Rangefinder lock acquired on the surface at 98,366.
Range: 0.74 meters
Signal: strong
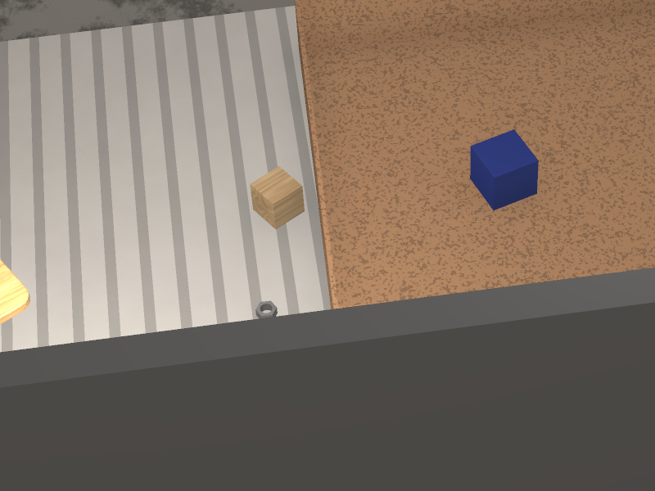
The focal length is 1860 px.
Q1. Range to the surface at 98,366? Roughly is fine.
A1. 0.74 meters

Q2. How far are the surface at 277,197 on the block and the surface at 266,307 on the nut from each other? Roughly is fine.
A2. 0.1 meters

